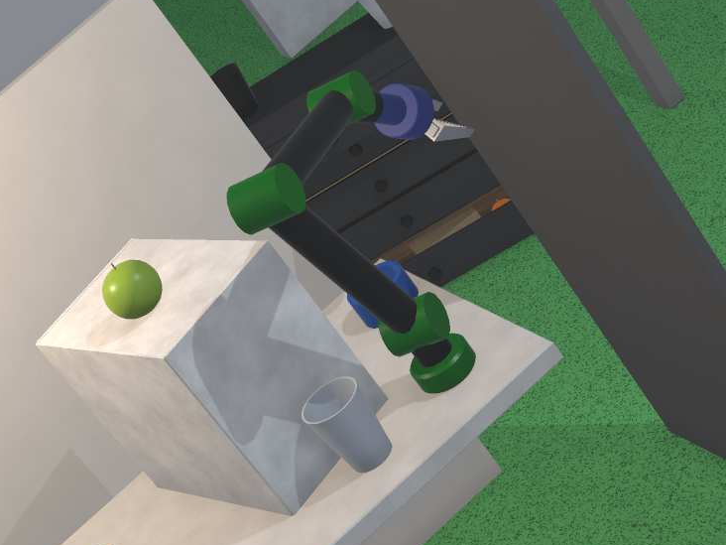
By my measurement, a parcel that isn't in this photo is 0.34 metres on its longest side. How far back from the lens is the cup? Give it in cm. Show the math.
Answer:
Actual span ≈ 12.6 cm
Edge pixels: (318, 389), (386, 457)
Span in pixels = sqrt((386 - 318)^2 + (457 - 389)^2) = 96 px
Focal length ≈ 1930 px
Distance = focal length * actual span / span in pixels = 1930 * 12.6 / 96 = 253.3 cm
